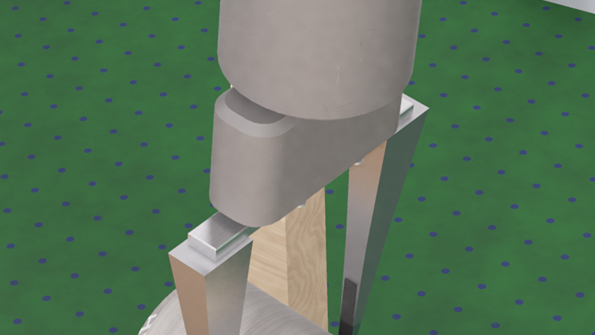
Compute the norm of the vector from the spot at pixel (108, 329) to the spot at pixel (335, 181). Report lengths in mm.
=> They're about 372 millimeters apart.
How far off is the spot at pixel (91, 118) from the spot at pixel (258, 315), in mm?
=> Straight line: 2026 millimeters.
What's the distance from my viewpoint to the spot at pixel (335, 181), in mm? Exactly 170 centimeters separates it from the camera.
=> The stated value is 1700 millimeters.
